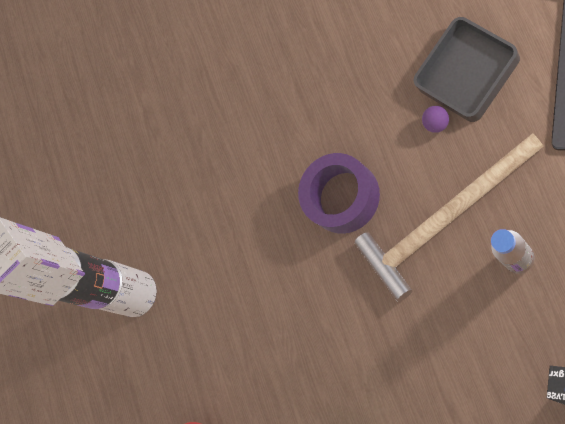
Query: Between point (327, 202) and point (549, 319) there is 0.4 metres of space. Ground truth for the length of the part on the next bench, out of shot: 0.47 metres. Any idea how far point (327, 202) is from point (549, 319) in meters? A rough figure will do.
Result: 0.4 metres
